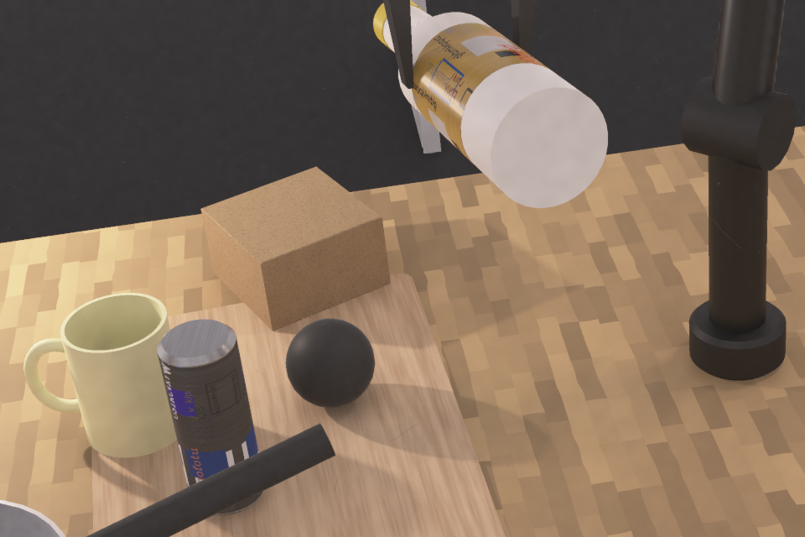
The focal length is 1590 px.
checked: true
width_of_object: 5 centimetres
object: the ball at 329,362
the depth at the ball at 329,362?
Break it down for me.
Real span = 5.0 cm (from the question)
Opposite edges: (299, 394), (361, 331)
Span in pixels = √((361 - 299)² + (394 - 331)²) = 88 px
Depth = focal length × real span / span in pixels = 1590 × 5.0 / 88 = 90.3 cm
